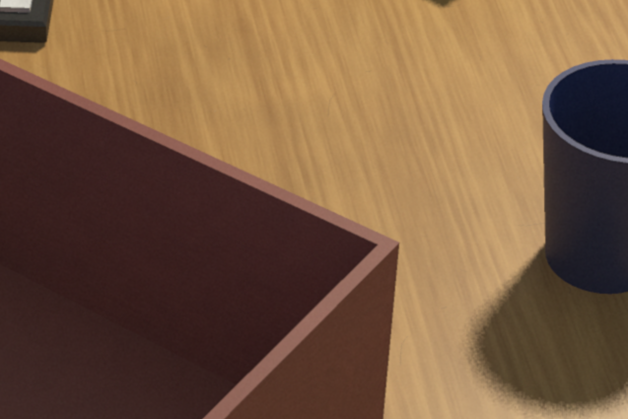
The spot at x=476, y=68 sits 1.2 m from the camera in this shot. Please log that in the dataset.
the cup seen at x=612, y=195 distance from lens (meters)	1.02
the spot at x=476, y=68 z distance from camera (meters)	1.2
